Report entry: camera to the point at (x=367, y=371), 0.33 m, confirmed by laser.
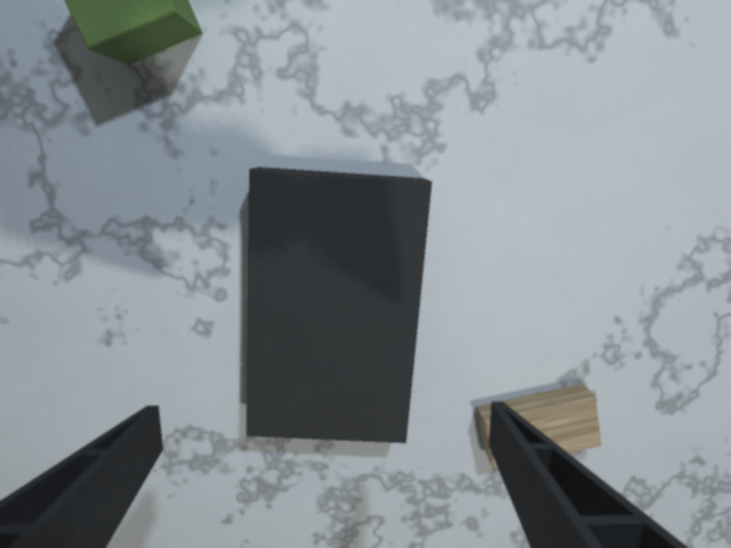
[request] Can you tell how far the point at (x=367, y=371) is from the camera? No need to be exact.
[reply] 0.33 m
